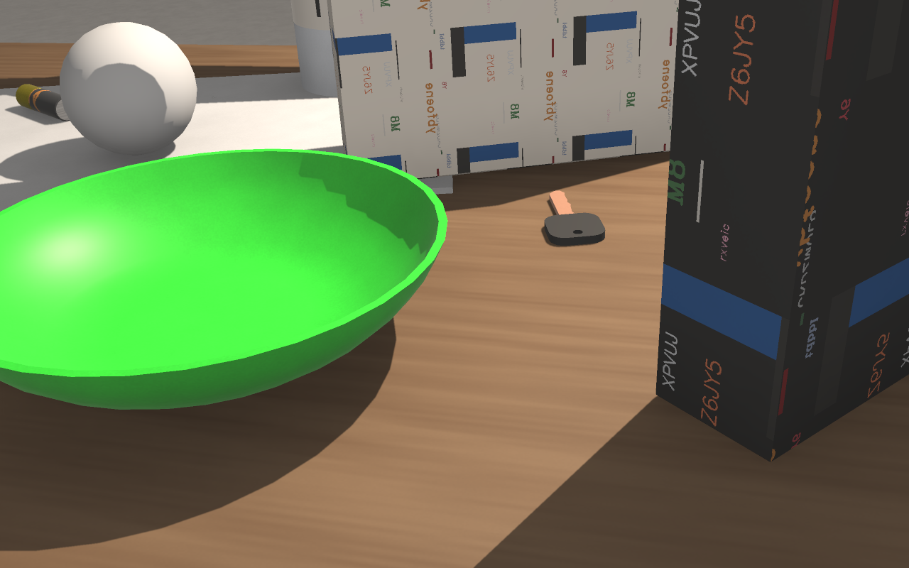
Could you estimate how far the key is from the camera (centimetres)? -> The key is at a depth of 39 centimetres.
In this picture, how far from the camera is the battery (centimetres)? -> Seen from the camera, the battery lies at a depth of 55.7 centimetres.
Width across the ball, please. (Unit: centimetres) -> Measured across, the ball comes to 6.4 centimetres.
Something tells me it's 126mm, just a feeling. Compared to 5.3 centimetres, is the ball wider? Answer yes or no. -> yes
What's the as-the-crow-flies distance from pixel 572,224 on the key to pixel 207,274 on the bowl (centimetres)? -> The distance from pixel 572,224 on the key to pixel 207,274 on the bowl is 14.8 centimetres.
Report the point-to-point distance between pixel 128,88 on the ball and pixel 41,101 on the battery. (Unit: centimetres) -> From pixel 128,88 on the ball to pixel 41,101 on the battery it is 13.5 centimetres.
